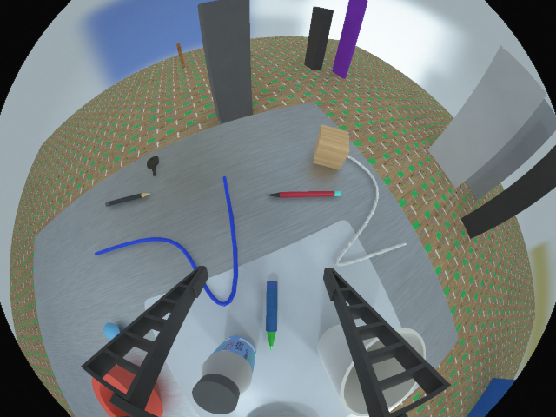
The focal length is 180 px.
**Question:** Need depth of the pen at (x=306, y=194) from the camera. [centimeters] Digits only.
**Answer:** 26.5

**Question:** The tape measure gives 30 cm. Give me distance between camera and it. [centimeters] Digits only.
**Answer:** 30

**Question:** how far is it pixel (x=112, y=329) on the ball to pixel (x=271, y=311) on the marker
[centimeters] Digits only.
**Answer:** 27.4

